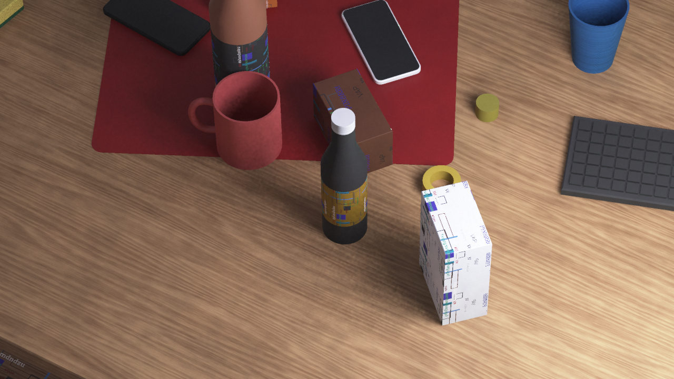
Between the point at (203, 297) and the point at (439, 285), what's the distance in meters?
My estimate is 0.31 metres.
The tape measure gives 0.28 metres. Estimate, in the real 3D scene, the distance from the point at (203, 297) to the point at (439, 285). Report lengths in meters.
Based on your figure, 0.28 metres.
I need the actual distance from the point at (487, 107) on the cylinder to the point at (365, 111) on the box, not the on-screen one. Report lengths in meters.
0.16 metres
